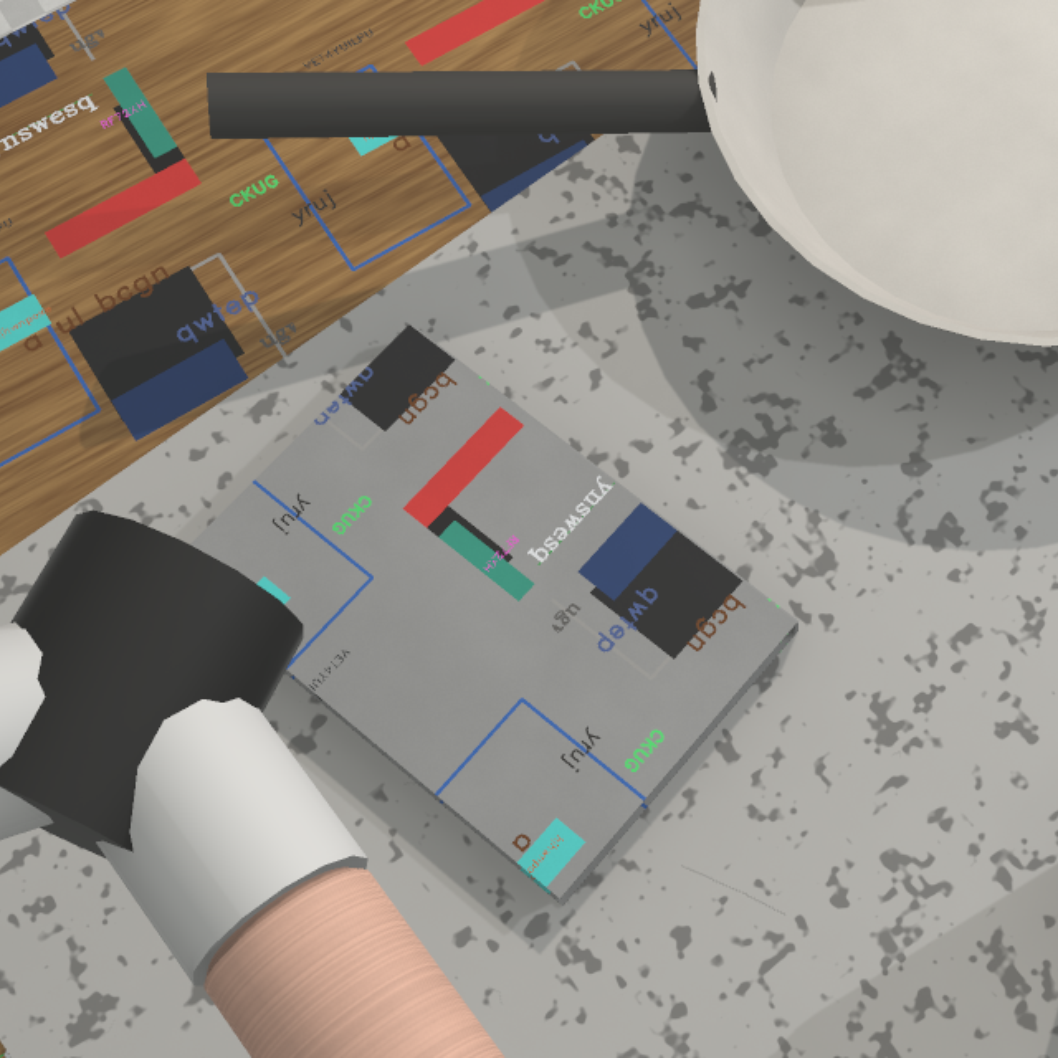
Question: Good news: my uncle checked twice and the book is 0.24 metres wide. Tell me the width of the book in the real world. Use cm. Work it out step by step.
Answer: True size ≈ 24.0 cm, as given
Answer: 24.0 cm
